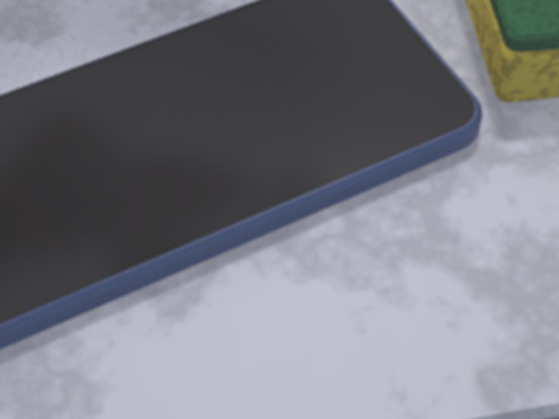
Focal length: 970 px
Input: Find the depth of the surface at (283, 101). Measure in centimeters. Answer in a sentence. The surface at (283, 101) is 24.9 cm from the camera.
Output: That's 24.9 cm.
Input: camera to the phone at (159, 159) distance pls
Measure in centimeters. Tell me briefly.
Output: 24 cm.
